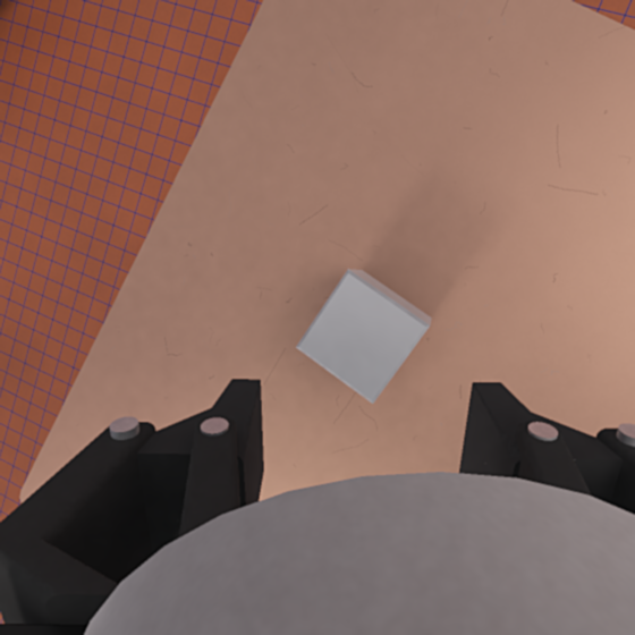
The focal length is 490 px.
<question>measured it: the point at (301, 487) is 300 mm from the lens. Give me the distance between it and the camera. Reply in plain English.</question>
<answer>The point at (301, 487) is at a depth of 300 mm.</answer>
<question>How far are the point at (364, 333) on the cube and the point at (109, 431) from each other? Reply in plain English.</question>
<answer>In the real scene, the point at (364, 333) on the cube and the point at (109, 431) are separated by 145 mm, point to point.</answer>
